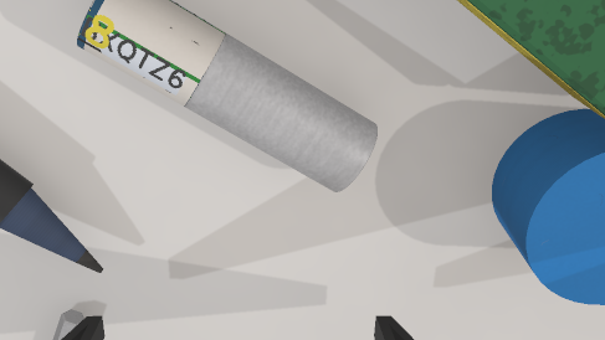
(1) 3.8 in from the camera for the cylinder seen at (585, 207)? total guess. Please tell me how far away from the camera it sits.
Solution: 5.2 in.
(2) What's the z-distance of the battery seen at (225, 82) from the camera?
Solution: 4.8 in.
